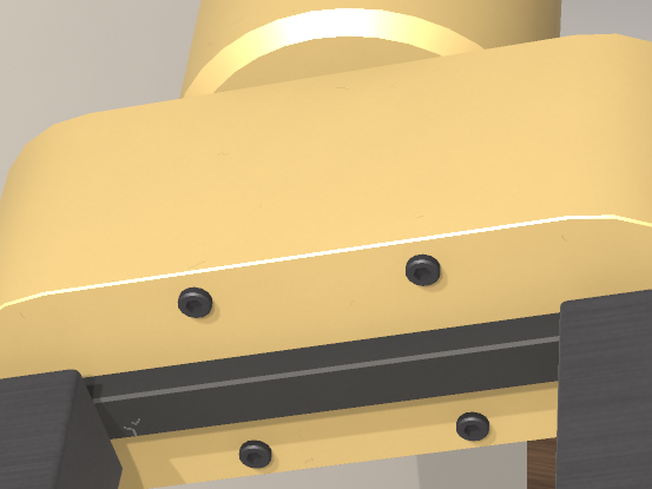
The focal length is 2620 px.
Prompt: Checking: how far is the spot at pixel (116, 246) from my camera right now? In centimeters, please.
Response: 38.5cm

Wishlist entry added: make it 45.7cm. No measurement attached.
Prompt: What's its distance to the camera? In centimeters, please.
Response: 38.5cm

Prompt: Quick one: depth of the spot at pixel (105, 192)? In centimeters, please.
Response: 39.6cm

